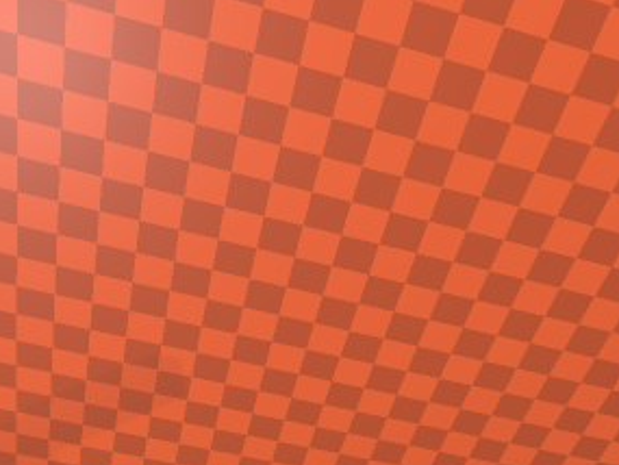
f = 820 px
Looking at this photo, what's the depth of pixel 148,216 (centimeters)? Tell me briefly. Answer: I'd estimate 20.8 cm.
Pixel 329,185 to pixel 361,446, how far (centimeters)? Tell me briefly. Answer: I'd say 9.2 cm.
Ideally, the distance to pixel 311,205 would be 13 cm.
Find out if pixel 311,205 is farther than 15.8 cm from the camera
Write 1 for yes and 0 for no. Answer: 1
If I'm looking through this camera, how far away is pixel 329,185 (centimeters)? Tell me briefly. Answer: Pixel 329,185 sits about 19.9 cm away.
